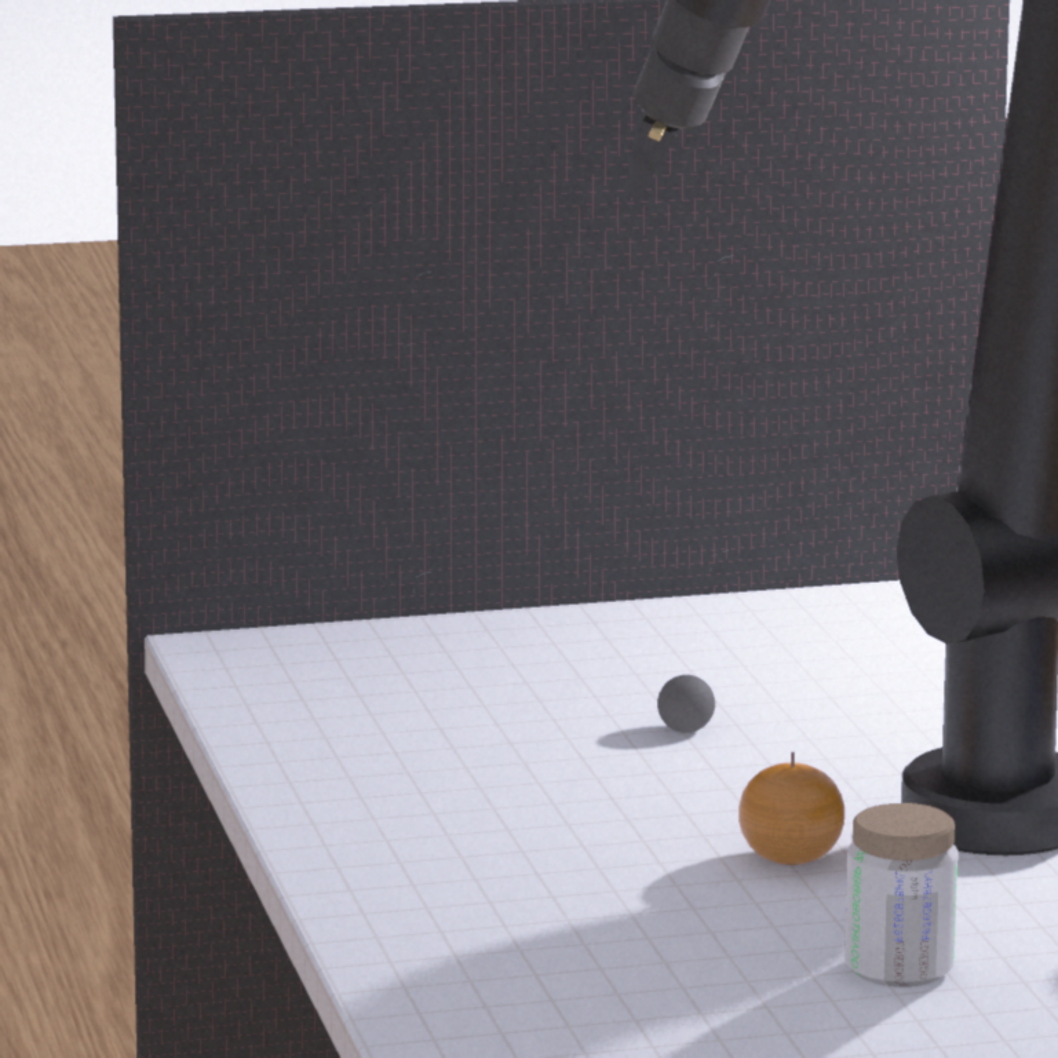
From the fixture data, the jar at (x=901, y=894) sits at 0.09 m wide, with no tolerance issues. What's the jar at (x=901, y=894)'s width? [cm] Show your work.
Actual size = 9.0 cm (your figure)
Answer: 9.0 cm
